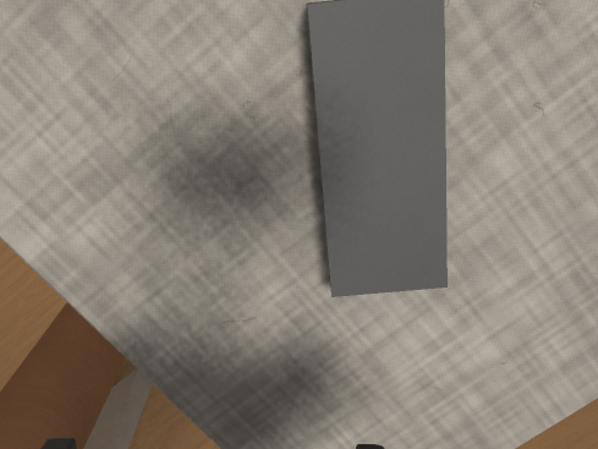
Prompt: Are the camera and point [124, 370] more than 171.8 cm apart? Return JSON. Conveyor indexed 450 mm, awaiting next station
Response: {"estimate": false}

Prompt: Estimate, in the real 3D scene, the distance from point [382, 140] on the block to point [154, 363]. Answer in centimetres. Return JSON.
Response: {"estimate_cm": 14.8}

